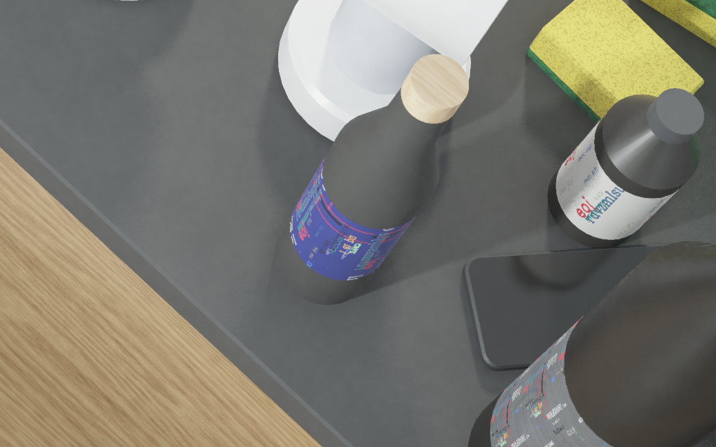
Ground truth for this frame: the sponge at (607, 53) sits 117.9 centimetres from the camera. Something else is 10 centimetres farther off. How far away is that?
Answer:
Going by the figure you gave, it's 127.9 centimetres.
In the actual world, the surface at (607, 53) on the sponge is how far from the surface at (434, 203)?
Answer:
I get 15.5 centimetres.
